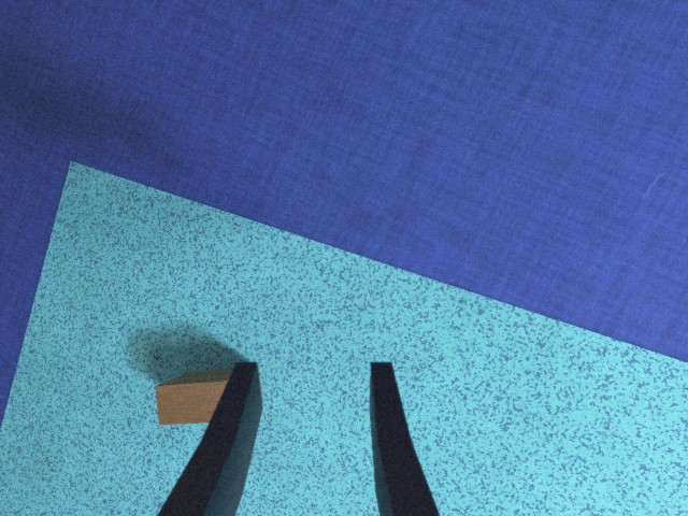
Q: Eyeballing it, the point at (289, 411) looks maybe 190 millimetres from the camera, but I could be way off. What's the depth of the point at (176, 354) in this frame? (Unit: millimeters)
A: 284
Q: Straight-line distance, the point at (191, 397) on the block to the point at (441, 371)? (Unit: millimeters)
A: 148
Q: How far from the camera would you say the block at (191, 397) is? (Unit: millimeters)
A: 242
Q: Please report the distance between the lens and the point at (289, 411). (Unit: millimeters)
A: 262
